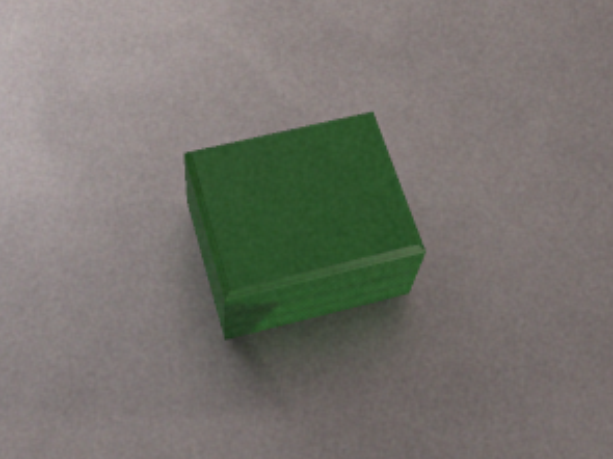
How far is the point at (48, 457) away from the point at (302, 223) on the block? 56 mm.
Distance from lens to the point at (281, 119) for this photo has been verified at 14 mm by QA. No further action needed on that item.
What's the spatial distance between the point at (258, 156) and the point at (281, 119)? 28 mm.
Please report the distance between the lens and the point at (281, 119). About 203 mm, going by the photo. Is 14 mm a typo?
